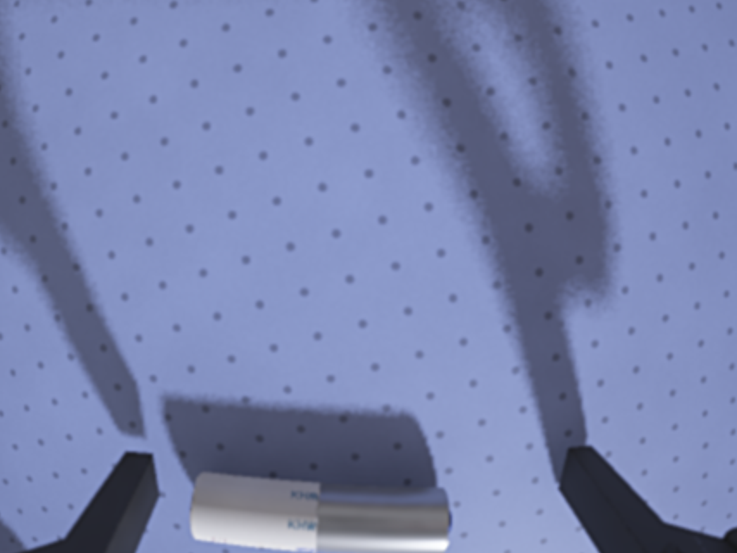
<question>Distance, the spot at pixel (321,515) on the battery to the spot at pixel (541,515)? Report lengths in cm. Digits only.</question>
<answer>5.1</answer>
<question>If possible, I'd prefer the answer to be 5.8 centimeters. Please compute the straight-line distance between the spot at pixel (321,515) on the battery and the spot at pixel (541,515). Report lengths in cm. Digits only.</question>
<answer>5.1</answer>
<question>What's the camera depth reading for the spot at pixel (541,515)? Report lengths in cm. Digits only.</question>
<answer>10.8</answer>
